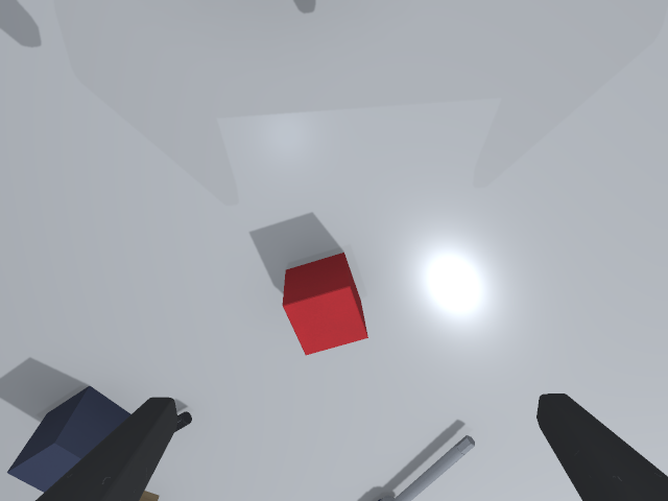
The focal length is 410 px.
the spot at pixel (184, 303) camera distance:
0.217 metres
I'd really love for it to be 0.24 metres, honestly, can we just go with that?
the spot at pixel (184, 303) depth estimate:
0.217 metres
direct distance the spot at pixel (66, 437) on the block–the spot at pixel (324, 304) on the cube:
0.157 metres
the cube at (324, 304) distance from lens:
0.183 metres
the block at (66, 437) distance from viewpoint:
0.213 metres
